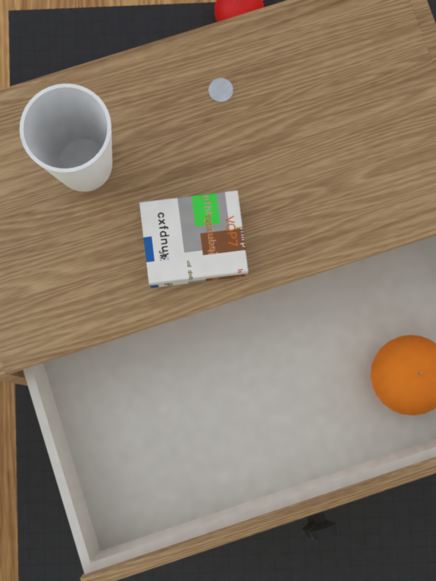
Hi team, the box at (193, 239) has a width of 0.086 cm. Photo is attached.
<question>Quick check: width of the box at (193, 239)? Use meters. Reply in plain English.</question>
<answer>It looks closer to 0.086 metres, so I'd double-check that 0.086 cm.</answer>
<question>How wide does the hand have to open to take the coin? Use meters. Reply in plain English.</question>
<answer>Somewhere near 0.022 metres.</answer>
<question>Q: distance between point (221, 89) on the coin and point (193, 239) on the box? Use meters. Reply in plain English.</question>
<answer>~0.148 metres</answer>
